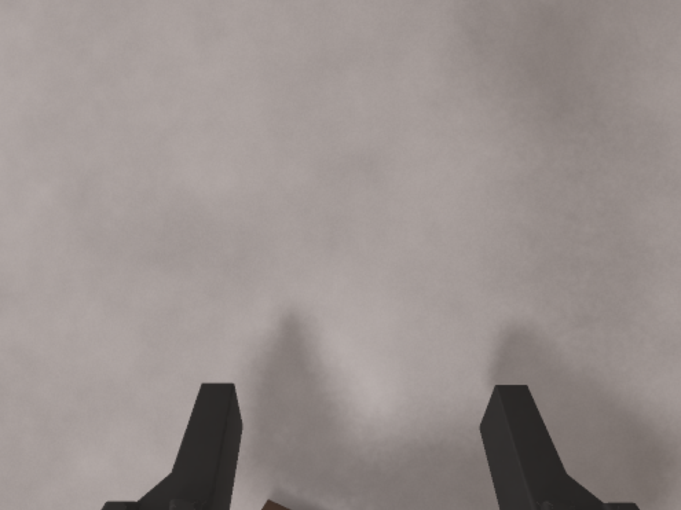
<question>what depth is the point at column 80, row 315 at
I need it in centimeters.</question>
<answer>Maybe 20.9 centimeters.</answer>
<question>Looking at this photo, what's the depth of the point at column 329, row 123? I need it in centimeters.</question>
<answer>Around 19.9 centimeters.</answer>
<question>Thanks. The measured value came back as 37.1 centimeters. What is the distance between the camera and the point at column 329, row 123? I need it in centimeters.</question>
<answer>Depth: 37.1 centimeters.</answer>
